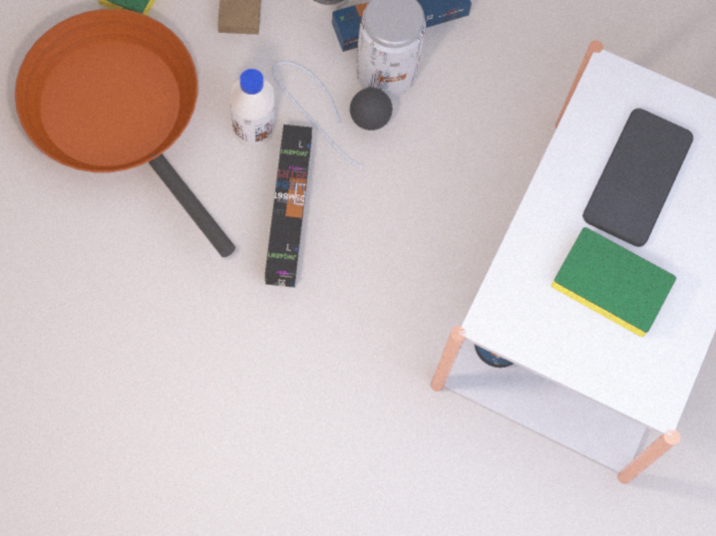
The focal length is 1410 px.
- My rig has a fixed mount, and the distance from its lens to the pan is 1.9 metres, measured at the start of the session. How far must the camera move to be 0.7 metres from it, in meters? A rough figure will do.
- 1.2 metres
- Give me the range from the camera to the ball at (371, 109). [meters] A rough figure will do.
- approximately 1.8 metres
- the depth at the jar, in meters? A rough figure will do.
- approximately 1.8 metres
